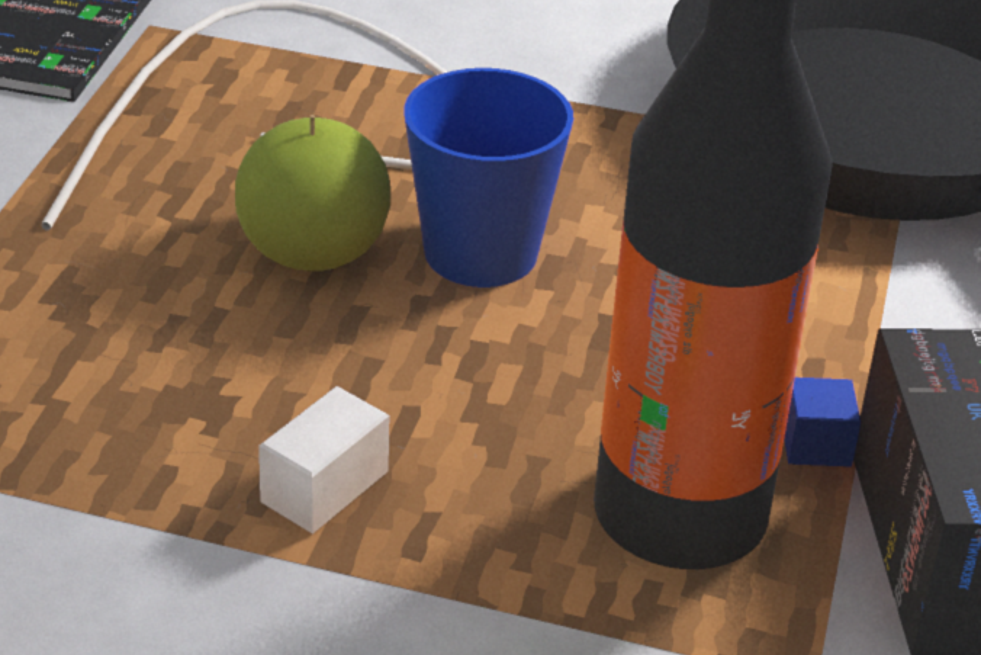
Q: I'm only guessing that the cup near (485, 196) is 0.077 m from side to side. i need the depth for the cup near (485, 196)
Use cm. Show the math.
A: Physical size ≈ 7.1 cm
Opposite edges: (410, 157), (553, 194)
Size in pixels = √((553 − 410)² + (194 − 157)²) = 148 px
Focal length ≈ 2030 px
Depth = focal length × physical size ÷ size in pixels = 2030 × 7.1 ÷ 148 = 97.4 cm
